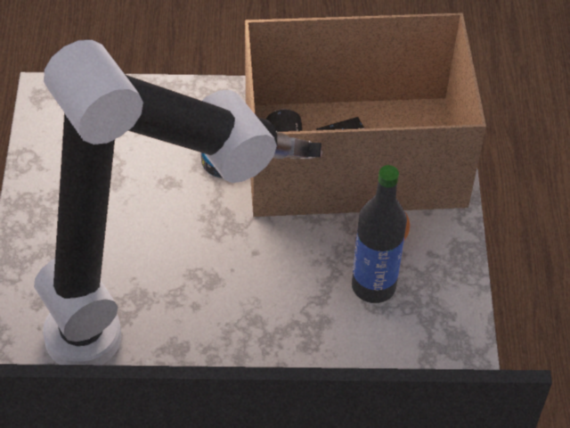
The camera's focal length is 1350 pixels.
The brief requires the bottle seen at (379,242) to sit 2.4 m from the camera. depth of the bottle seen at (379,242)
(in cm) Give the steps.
Real size ≈ 7.3 cm
Endpoints: (357, 230), (403, 237)
Apparent size = sqrt((403 - 357)^2 + (237 - 230)^2) = 47 px
Distance from the camera = focal length * real size / apparent size = 1350 * 7.3 / 47 = 209.7 cm
